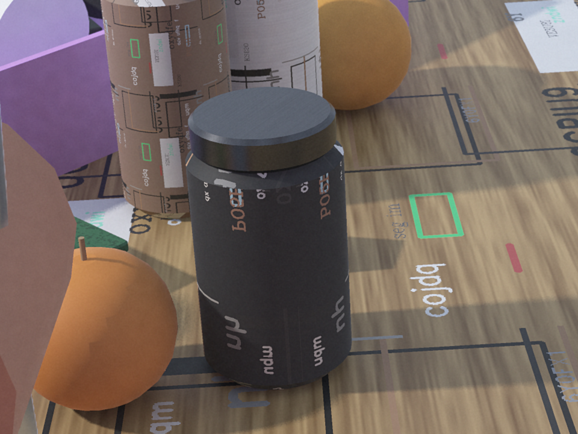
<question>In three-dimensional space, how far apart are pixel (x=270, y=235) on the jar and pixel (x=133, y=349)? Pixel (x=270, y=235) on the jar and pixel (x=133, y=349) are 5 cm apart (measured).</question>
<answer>Straight line: 5 cm.</answer>
